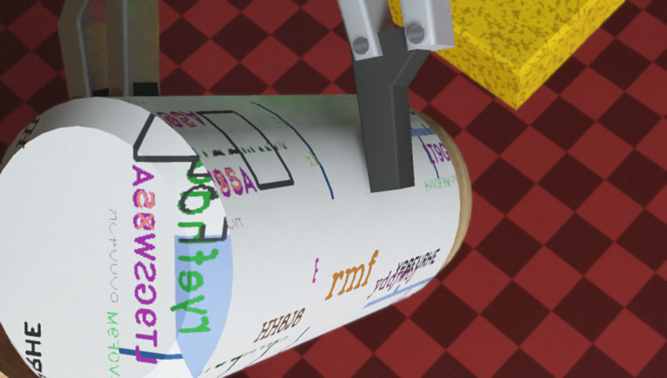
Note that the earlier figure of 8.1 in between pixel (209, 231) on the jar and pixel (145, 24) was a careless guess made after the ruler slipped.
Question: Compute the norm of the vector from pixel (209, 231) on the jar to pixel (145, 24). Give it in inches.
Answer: Approximately 4.5 in

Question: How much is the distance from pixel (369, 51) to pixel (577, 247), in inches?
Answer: Approximately 40.3 in

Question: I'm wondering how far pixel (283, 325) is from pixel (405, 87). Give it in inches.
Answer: Approximately 2.8 in

